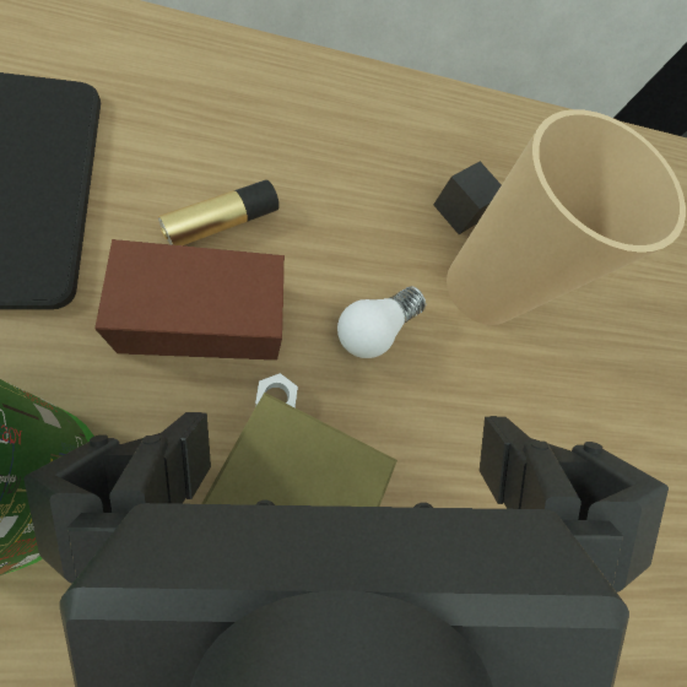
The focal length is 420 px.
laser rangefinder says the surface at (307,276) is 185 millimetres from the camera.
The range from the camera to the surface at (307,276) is 185 millimetres.
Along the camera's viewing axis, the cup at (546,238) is 132 millimetres out.
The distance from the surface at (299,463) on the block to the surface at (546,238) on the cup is 103 millimetres.
